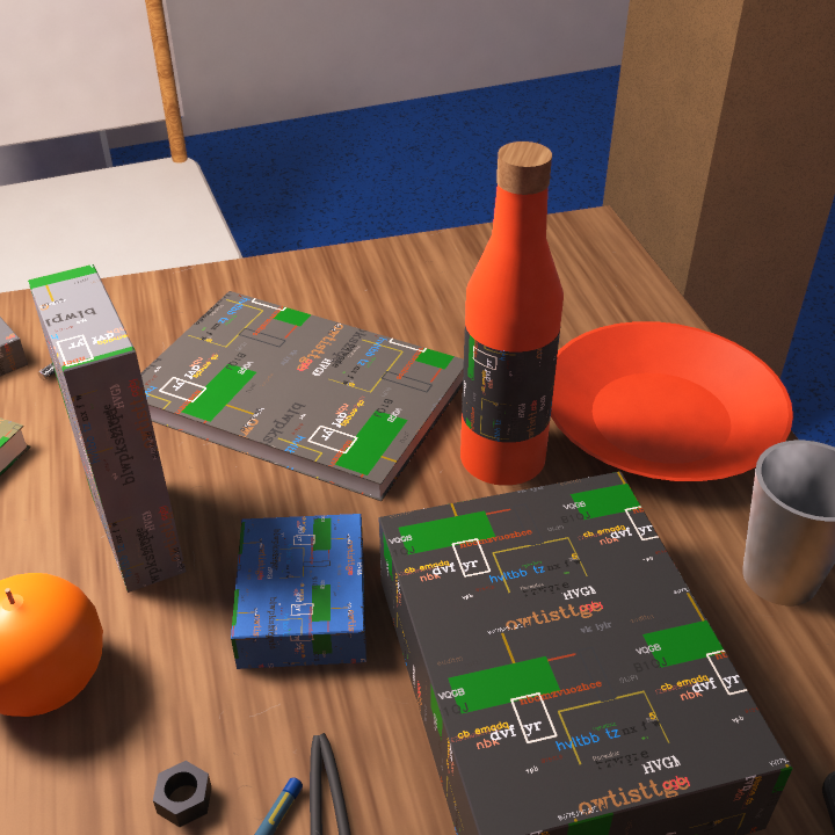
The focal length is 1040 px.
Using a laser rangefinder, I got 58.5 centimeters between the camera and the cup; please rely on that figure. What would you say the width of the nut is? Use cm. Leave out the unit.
2.9
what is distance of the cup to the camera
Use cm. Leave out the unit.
58.5
